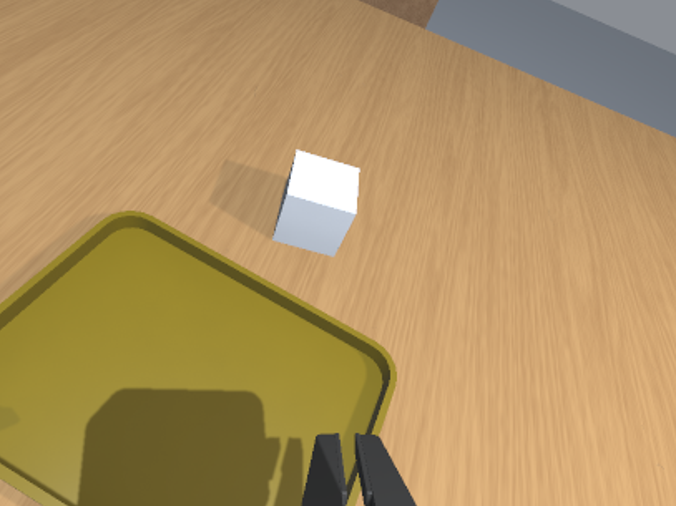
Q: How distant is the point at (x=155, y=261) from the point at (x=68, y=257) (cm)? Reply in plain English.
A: About 4 cm.
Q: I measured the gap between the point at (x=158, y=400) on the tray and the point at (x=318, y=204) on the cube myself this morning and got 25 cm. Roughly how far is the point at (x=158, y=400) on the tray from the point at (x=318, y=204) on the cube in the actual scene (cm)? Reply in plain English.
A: It's 25 cm, as stated.
